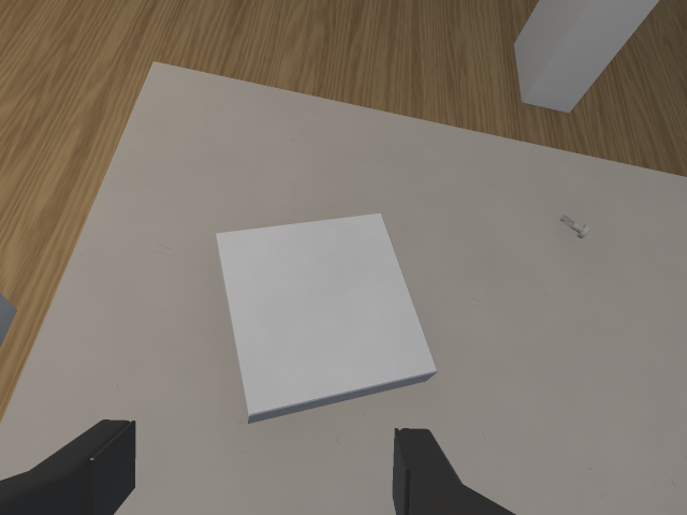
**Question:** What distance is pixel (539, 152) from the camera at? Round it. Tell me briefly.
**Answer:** 18 inches, roughly.

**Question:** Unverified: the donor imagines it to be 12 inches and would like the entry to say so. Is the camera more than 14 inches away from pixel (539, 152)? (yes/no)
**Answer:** Yes

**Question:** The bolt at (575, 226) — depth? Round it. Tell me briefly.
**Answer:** 16 inches.

